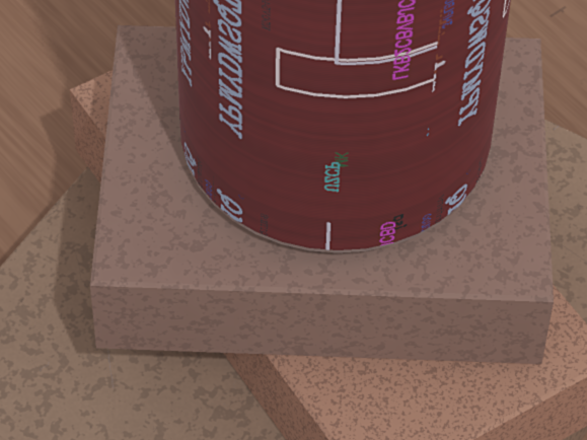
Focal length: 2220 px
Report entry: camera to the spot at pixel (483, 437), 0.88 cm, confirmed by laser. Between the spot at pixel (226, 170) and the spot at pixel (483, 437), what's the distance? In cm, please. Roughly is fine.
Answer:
8 cm
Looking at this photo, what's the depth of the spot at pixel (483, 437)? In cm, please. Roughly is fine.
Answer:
Roughly 46 cm. The 0.88 cm figure must have the wrong number or unit.
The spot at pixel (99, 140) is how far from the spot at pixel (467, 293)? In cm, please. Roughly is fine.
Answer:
11 cm
